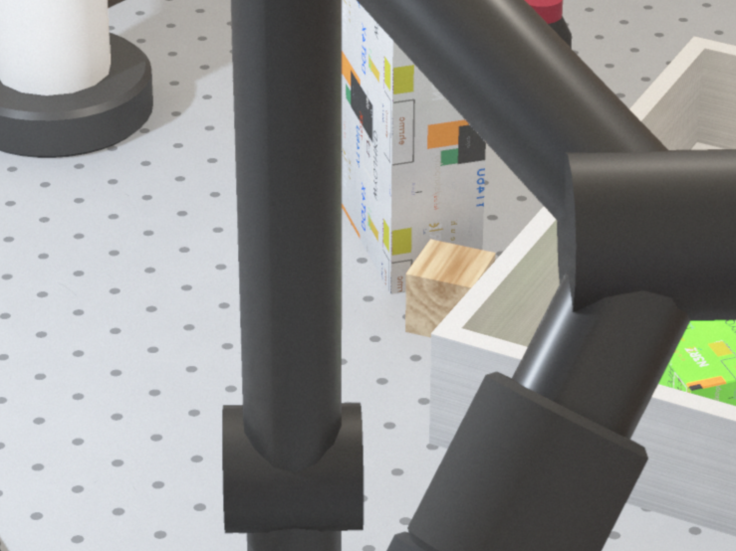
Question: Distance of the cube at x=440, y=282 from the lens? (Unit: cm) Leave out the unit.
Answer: 154.4

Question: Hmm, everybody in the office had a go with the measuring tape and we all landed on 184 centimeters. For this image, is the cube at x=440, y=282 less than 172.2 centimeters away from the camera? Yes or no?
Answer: No.

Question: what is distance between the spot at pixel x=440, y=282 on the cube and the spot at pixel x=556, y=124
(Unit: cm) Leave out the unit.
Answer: 72.5

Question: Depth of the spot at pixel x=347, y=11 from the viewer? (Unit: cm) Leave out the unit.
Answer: 191

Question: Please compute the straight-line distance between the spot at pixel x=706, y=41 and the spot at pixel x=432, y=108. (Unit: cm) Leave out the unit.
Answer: 32.2

